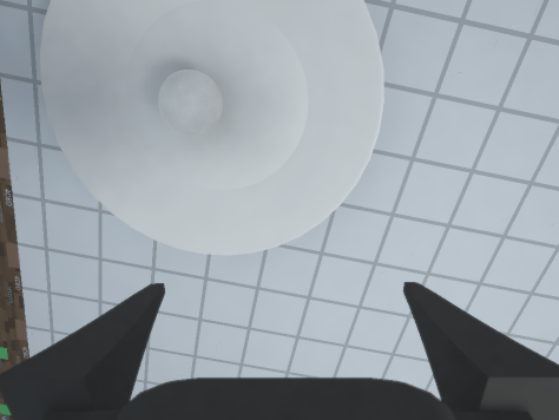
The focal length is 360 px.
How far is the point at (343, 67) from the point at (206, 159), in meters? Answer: 0.123 m
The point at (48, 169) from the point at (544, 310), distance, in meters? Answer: 0.456 m
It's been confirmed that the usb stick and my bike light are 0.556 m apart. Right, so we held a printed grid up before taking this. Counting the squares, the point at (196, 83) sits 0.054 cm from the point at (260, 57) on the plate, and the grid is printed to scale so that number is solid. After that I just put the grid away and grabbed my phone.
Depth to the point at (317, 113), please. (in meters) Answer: 0.268 m
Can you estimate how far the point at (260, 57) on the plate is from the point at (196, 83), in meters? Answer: Roughly 0.054 m. The 0.054 cm figure must have the wrong number or unit.
